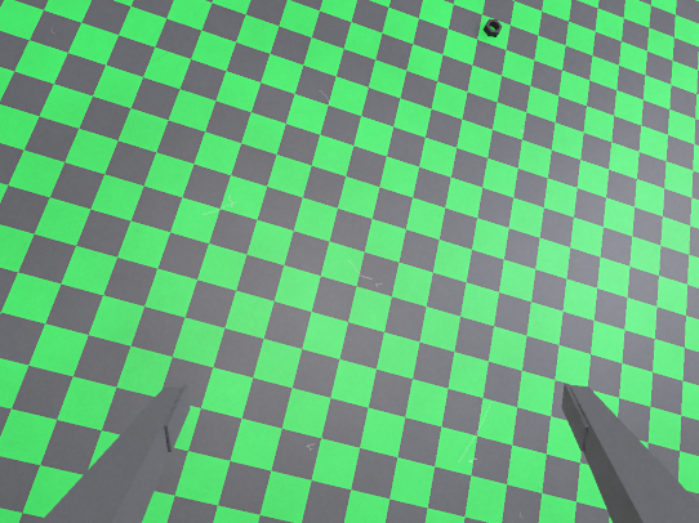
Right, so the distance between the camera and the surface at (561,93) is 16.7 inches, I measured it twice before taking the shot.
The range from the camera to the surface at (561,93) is 16.7 inches.
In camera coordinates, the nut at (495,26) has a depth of 16.7 inches.
